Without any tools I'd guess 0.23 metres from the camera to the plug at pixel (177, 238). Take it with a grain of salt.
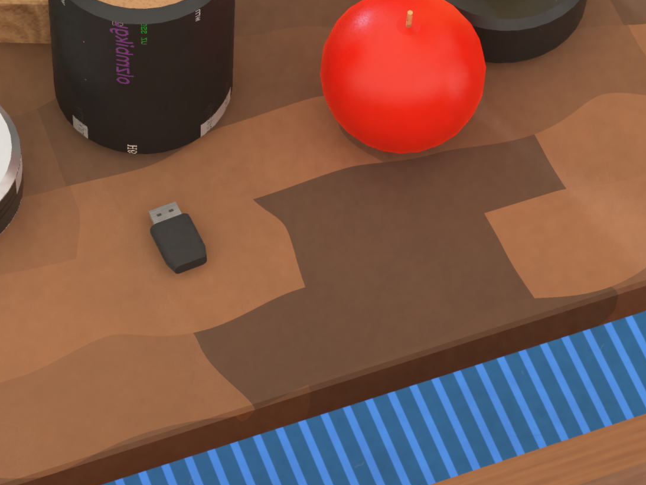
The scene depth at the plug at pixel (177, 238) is 1.24 metres.
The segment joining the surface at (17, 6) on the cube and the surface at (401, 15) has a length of 0.19 metres.
